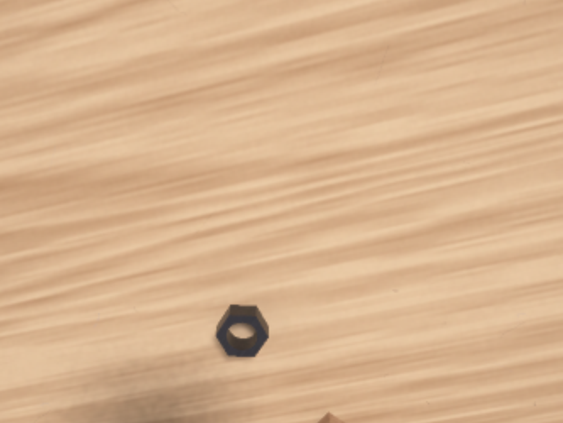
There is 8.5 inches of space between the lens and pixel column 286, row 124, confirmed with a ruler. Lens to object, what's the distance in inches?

8.5

